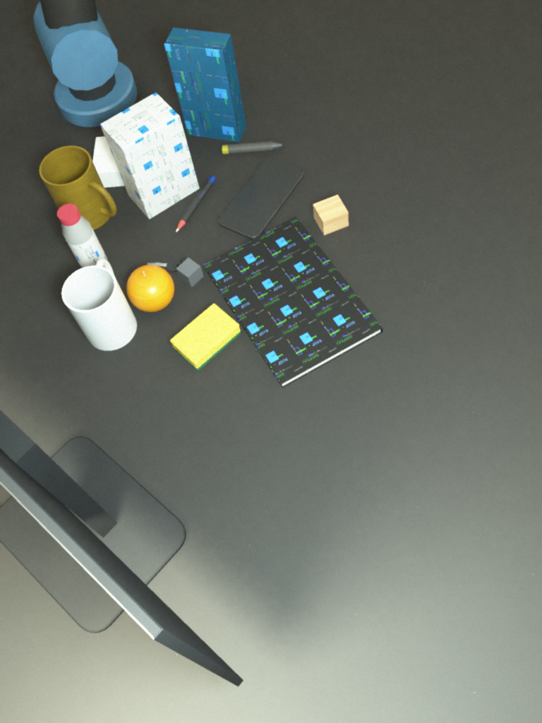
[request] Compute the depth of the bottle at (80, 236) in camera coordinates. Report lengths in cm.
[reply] 104.2 cm.
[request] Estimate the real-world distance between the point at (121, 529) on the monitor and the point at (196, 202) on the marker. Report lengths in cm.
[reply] 53.1 cm.
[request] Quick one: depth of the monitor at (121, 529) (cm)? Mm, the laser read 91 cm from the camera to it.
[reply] 91 cm.
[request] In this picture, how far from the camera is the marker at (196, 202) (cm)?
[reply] 115.4 cm.
